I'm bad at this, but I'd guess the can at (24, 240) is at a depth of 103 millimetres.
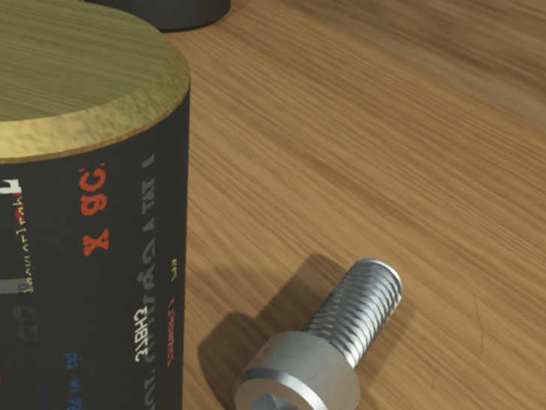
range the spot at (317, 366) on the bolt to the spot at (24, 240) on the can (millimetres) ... 106
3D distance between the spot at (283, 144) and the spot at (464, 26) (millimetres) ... 129
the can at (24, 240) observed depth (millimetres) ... 121
